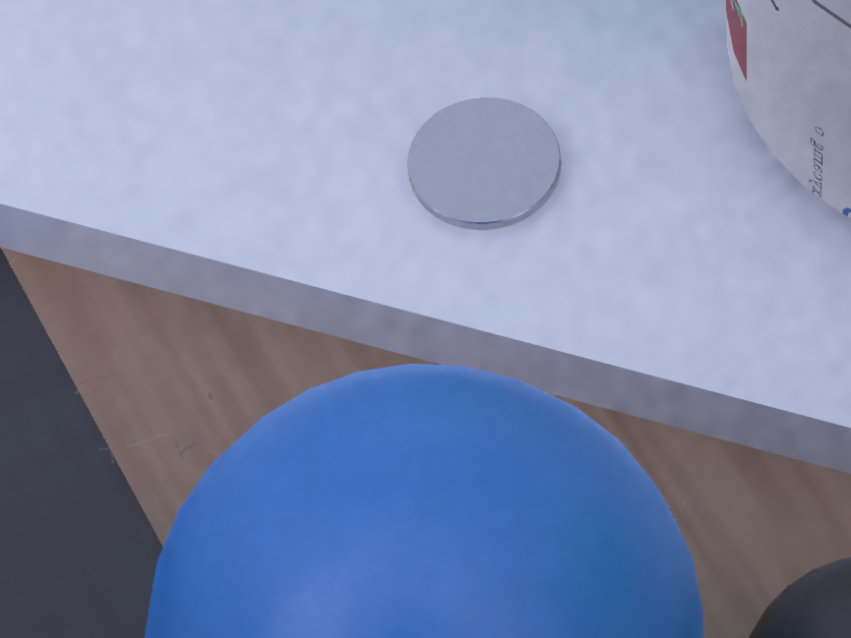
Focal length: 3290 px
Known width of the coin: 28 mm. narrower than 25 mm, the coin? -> no
